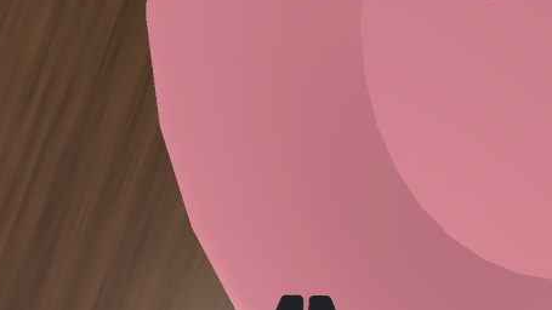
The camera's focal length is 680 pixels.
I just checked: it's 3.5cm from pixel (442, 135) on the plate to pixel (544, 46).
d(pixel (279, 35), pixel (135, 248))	5.3cm.
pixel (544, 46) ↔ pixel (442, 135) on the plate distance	3.5cm.
